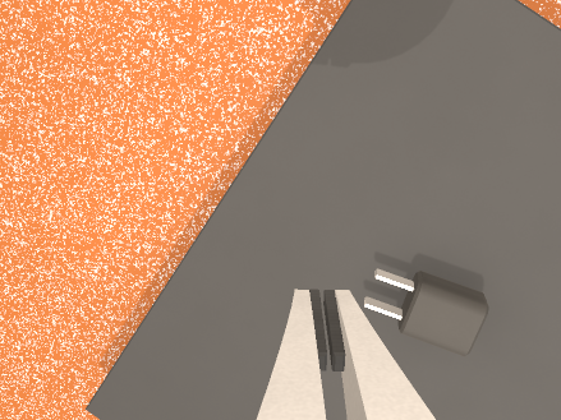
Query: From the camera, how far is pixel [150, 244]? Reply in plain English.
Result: The camera is separated from pixel [150, 244] by 0.269 meters.
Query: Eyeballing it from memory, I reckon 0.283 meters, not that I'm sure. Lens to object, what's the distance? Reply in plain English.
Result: Pixel [150, 244] has a depth from the camera of 0.269 meters.
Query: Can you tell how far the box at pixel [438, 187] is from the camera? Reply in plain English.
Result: Along the camera's viewing axis, the box at pixel [438, 187] is 0.211 meters out.
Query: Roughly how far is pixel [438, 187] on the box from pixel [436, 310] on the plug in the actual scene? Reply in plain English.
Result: Pixel [438, 187] on the box and pixel [436, 310] on the plug are 0.046 meters apart.
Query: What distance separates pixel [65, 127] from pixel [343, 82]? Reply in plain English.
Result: Pixel [65, 127] and pixel [343, 82] are 0.136 meters apart.
